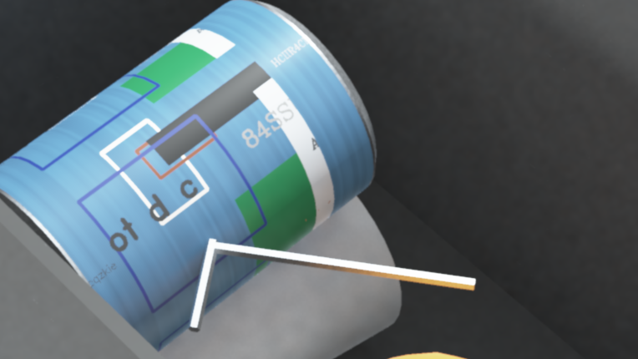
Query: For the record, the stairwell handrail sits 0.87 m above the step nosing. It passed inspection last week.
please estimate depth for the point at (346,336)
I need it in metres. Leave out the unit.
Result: 0.663
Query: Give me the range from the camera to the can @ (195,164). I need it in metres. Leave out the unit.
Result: 0.571
